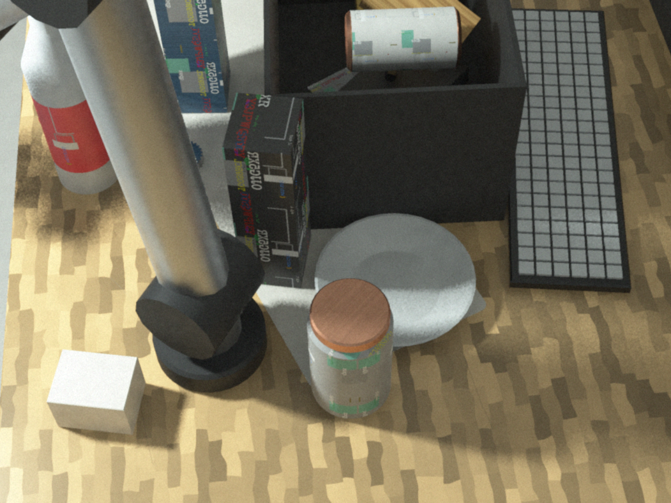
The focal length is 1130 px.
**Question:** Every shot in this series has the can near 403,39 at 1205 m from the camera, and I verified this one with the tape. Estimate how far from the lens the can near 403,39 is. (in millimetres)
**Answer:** 1205 m can't be right. It looks like about 1205 millimeters.

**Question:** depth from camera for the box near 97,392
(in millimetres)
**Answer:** 1123 millimeters.

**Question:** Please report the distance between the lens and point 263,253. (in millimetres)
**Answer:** 1208 millimeters.

